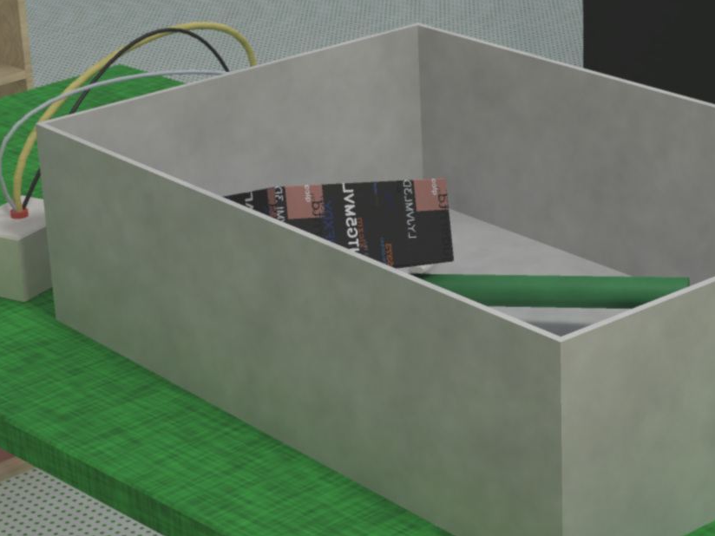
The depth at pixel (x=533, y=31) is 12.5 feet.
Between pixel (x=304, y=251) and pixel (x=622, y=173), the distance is 1 foot.
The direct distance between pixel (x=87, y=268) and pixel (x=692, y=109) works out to 1.2 feet.
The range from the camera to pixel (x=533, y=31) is 12.5 feet.
